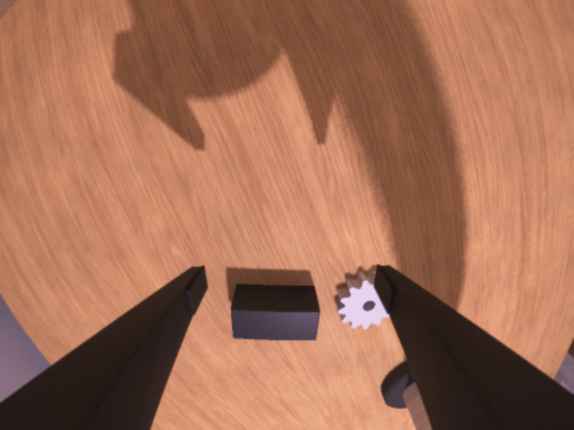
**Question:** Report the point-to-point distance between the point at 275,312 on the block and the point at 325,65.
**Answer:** It's about 17.7 cm.

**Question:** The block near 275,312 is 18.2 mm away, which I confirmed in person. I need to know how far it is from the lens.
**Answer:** Roughly 18.2 cm. The 18.2 mm figure must have the wrong number or unit.

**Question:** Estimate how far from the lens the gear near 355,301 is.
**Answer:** 20.7 cm from the camera.

